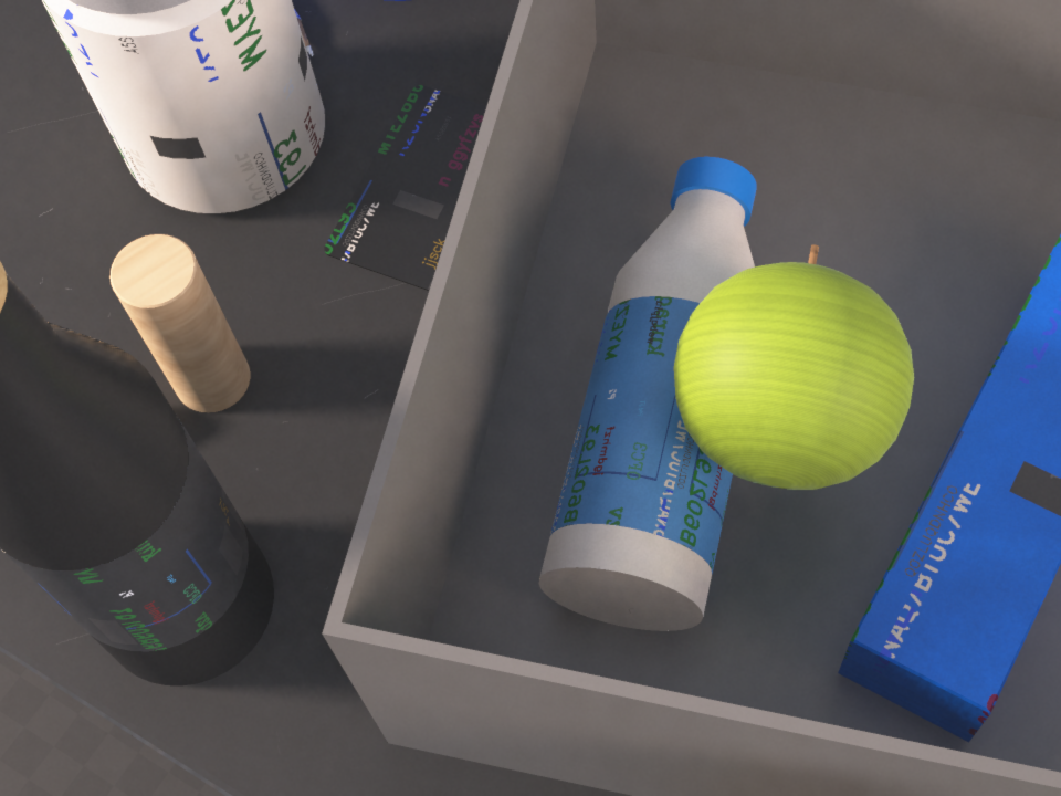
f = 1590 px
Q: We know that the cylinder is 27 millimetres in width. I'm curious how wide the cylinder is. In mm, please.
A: 27 millimetres
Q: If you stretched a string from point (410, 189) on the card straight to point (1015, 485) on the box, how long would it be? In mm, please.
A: 262 millimetres
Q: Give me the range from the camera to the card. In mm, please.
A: 627 millimetres
